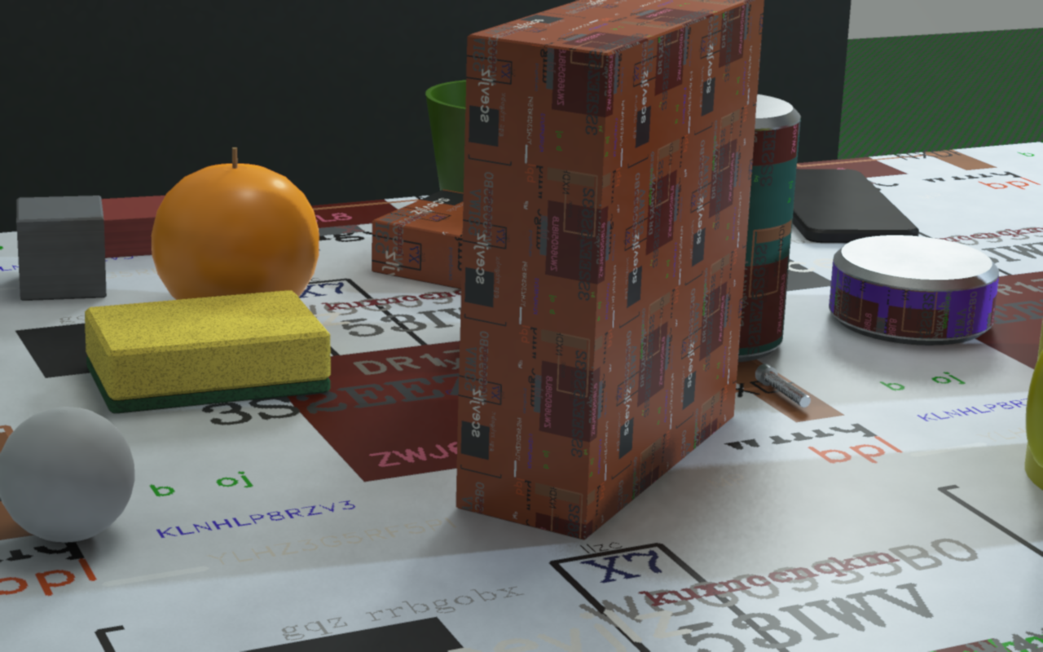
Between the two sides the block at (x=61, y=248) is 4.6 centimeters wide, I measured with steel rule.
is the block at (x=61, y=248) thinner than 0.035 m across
no
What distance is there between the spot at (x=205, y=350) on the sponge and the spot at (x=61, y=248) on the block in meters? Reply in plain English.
The straight-line distance between the spot at (x=205, y=350) on the sponge and the spot at (x=61, y=248) on the block is 0.181 m.
